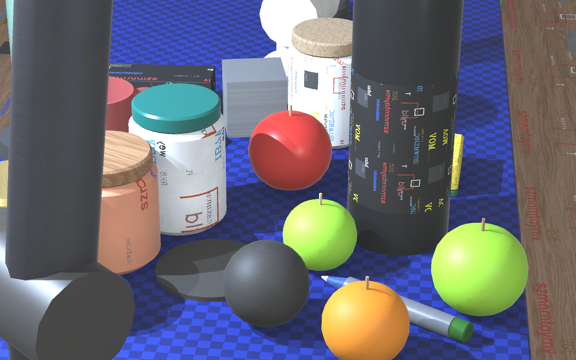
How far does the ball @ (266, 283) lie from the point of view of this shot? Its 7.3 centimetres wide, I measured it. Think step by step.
Physical span = 7.3 cm (given)
Edges: (222, 283), (309, 283)
Apparent span = 309 − 222 = 87 px
Focal length ≈ 1350 px
Distance = focal length × physical span ÷ apparent span = 1350 × 7.3 ÷ 87 = 113.3 cm
